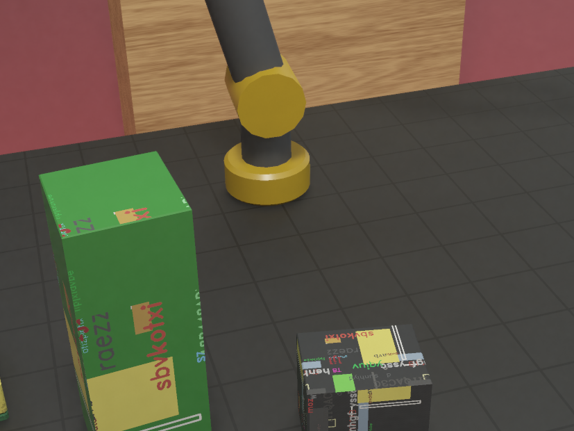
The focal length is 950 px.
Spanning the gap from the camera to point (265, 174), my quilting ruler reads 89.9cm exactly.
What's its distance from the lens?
That's 89.9cm.

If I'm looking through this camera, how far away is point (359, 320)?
The depth is 76.6cm.

